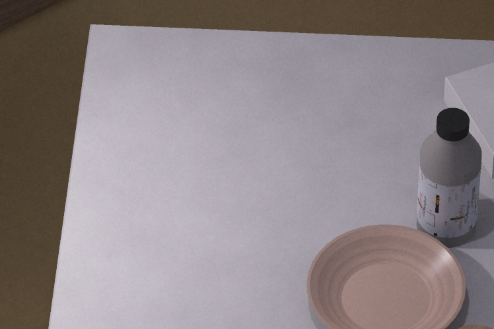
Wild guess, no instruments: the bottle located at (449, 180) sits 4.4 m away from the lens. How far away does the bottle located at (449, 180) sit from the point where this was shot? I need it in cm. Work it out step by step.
Physical size ~ 5.7 cm
Opposite edges: (418, 175), (480, 179)
Size in the image = sqrt((480 - 418)**2 + (179 - 175)**2) = 62 px
Focal length ~ 2740 px
Depth = focal length * physical size / size in the image = 2740 * 5.7 / 62 = 251.9 cm
